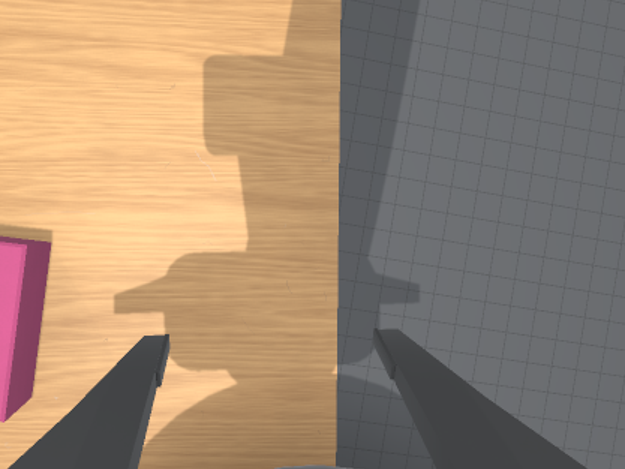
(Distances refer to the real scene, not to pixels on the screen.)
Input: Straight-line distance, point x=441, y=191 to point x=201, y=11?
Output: 5.5 inches
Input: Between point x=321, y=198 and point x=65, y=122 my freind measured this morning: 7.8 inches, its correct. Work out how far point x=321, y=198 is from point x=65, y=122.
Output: 7.8 inches
